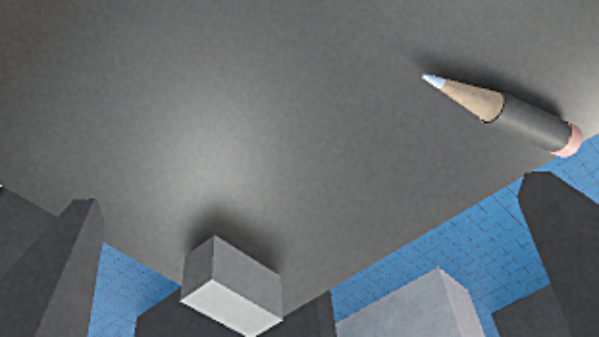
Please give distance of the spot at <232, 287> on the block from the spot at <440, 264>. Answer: 168.3 cm
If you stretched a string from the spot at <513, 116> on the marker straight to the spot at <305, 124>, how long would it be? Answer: 9.4 cm
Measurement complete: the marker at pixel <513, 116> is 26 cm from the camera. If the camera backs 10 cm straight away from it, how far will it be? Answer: 36 cm
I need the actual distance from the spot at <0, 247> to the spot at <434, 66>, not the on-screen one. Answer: 52.1 cm
